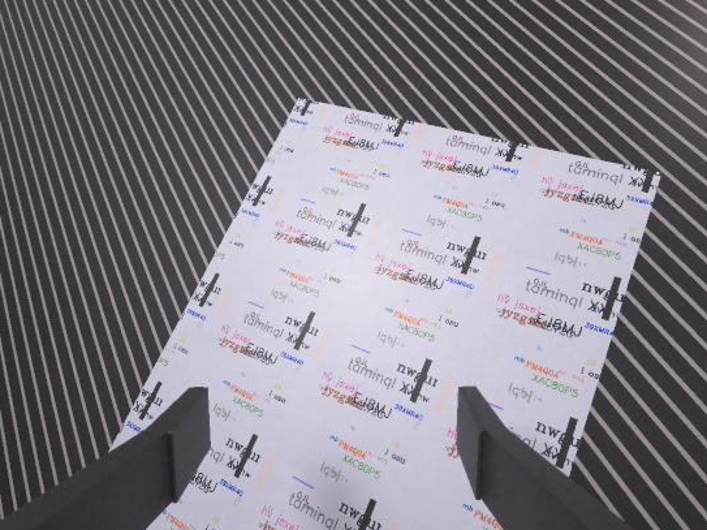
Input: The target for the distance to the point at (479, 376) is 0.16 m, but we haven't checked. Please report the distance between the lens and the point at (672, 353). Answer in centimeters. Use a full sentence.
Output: Relative to the camera, the point at (672, 353) sits at a depth of 18.6 centimeters.
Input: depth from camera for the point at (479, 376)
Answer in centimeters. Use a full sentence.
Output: The range from the camera to the point at (479, 376) is 20.7 centimeters.
